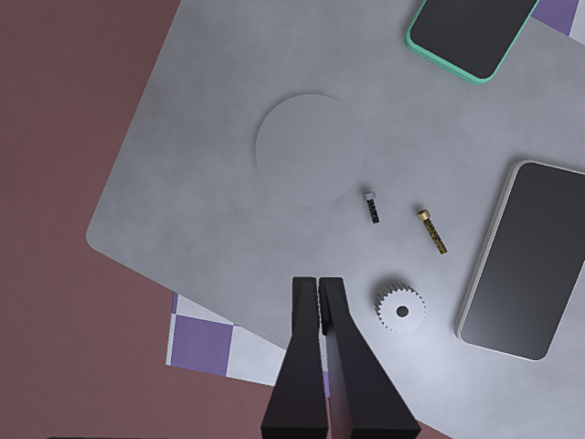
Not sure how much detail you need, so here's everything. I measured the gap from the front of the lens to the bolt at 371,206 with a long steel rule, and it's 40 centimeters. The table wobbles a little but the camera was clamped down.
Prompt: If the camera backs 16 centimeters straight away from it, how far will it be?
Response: 56 centimeters

